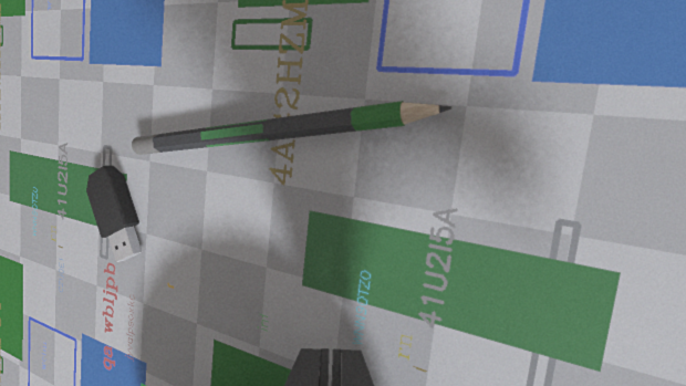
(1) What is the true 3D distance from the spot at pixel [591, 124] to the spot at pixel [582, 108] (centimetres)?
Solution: Approximately 0.4 centimetres
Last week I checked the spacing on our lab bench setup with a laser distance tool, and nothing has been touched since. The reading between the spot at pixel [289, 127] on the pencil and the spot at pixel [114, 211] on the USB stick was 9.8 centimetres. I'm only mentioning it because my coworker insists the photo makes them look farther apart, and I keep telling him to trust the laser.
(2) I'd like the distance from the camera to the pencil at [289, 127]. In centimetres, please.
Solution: Approximately 14.5 centimetres
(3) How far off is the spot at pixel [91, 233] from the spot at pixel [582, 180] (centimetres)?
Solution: Approximately 21.4 centimetres
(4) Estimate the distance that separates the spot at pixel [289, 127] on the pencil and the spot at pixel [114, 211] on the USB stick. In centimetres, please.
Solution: 9.8 centimetres
